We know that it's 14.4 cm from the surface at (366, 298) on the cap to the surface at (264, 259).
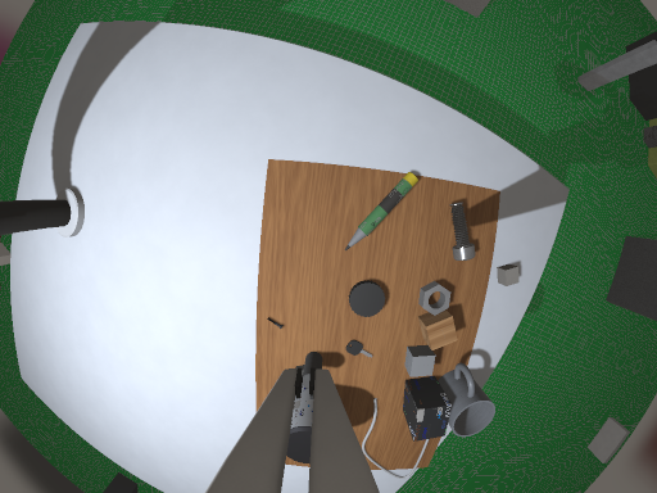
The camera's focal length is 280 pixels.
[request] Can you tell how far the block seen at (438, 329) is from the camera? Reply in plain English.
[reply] The depth is 33.9 cm.
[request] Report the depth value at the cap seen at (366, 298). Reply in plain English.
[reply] Depth: 36 cm.
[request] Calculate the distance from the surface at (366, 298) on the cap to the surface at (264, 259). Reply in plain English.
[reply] The stated value is 14.4 cm.
